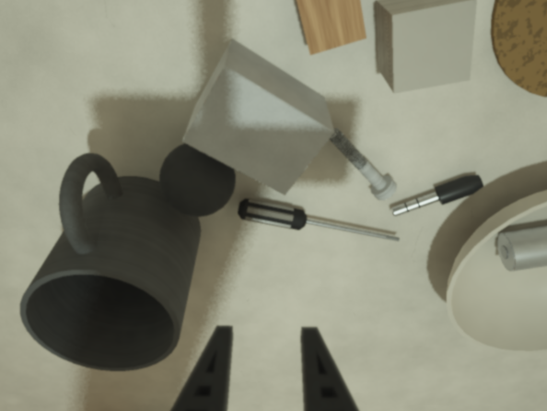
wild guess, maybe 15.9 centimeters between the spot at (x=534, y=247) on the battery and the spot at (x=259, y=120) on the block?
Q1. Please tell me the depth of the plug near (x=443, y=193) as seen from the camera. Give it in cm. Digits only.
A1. 26.1

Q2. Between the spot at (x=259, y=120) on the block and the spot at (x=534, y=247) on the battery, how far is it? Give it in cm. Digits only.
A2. 19.7

